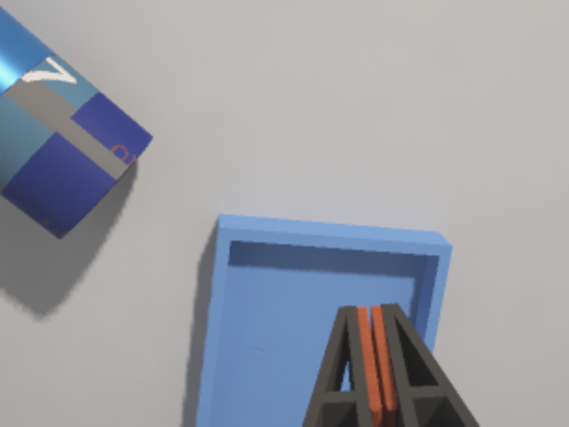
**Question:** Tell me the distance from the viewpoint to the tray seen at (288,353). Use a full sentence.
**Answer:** Measured from the camera, the tray seen at (288,353) is 187 millimetres away.

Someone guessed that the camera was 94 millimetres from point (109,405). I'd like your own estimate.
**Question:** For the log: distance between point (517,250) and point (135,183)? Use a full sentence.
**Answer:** The 3D distance between point (517,250) and point (135,183) comes to 118 millimetres.

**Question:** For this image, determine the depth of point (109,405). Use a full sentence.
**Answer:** In camera coordinates, point (109,405) has a depth of 189 millimetres.

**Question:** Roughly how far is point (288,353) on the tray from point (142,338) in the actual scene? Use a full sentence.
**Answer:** The 3D distance between point (288,353) on the tray and point (142,338) comes to 43 millimetres.

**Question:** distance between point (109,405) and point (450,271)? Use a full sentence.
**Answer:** The vector from point (109,405) to point (450,271) has a length of 110 millimetres.

